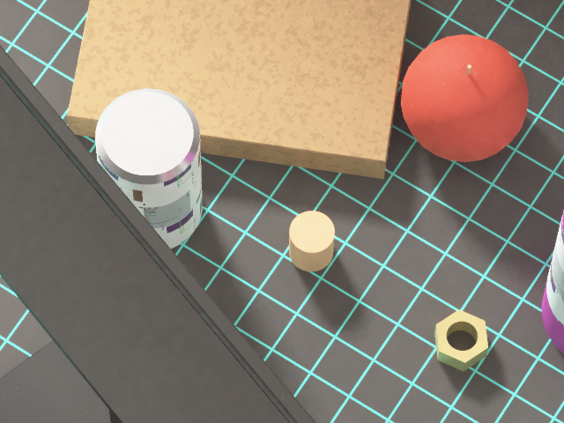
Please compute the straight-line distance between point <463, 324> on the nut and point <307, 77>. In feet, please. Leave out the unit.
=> 0.6
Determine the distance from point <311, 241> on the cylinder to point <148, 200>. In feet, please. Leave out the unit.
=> 0.4
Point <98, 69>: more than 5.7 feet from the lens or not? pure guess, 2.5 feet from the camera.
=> yes
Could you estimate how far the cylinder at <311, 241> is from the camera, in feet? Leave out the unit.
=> 6.7
